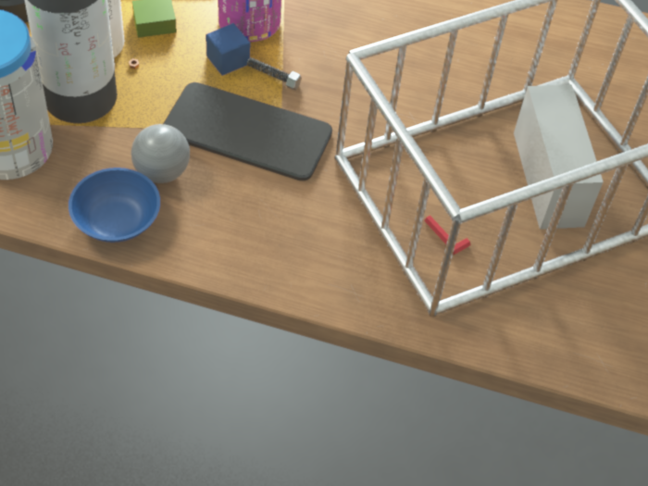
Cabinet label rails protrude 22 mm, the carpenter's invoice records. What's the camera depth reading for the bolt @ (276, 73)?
1216 mm
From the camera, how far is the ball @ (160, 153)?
1093 mm
